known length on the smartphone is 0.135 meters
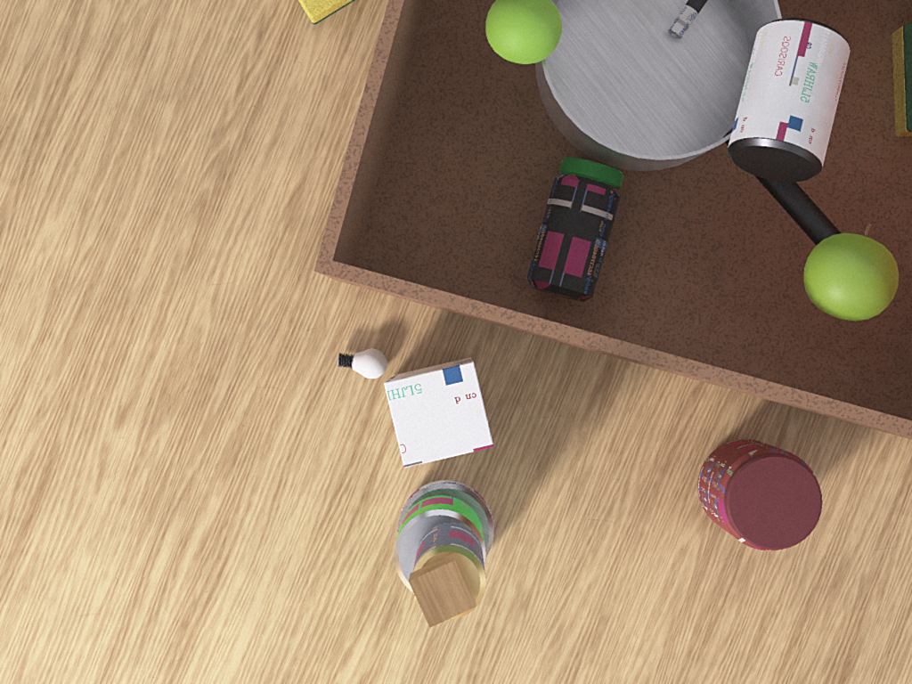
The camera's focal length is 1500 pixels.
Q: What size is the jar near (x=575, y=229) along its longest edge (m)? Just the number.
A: 0.118
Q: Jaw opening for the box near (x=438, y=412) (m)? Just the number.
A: 0.069
